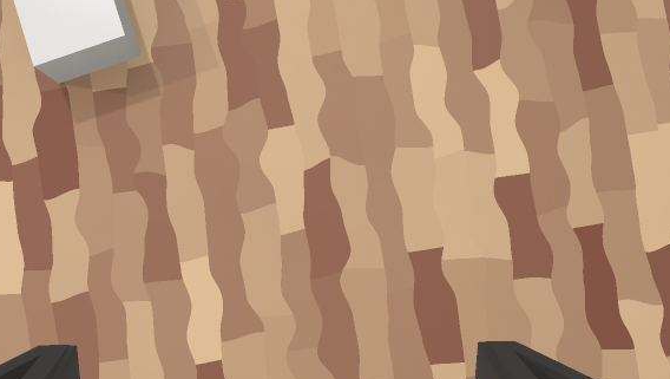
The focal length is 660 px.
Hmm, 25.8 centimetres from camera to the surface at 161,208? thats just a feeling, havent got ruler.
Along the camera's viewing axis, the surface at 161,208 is 21.9 centimetres out.
